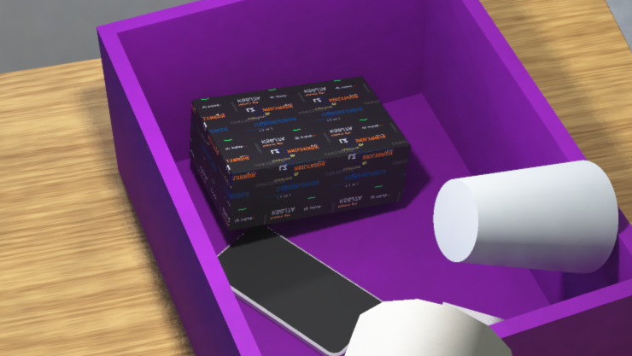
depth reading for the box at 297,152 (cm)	130.2
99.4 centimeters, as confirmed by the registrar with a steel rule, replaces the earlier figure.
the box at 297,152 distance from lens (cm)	99.4
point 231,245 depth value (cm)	102
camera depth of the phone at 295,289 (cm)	99.6
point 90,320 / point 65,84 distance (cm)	21.3
